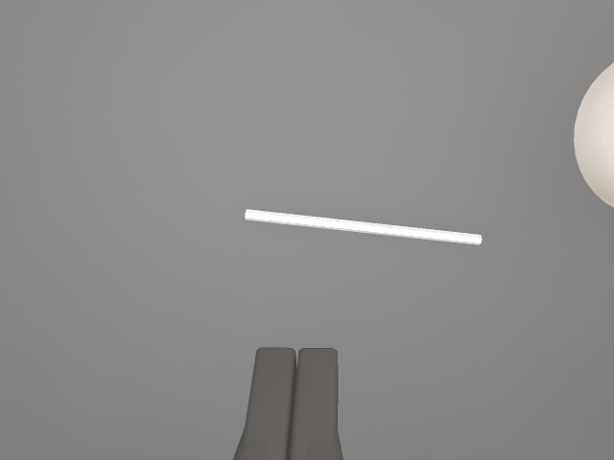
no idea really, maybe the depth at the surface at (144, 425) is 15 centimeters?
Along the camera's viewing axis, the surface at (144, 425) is 17 centimeters out.
